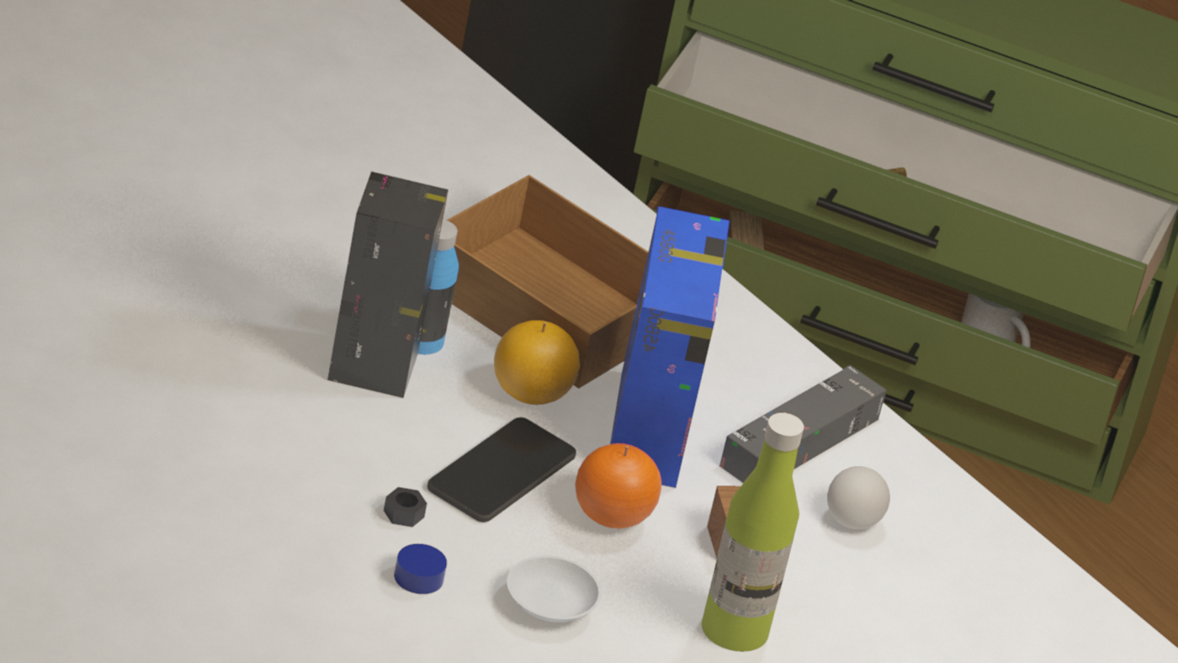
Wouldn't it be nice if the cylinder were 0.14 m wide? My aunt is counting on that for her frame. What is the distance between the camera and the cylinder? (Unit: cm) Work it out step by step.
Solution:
True size ~ 4.3 cm
Edges: (395, 563), (444, 573)
Size in pixels = sqrt((444 - 395)**2 + (573 - 563)**2) = 50 px
Focal length ~ 4760 px
Distance from the camera = focal length * true size / size in pixels = 4760 * 4.3 / 50 = 409.4 cm
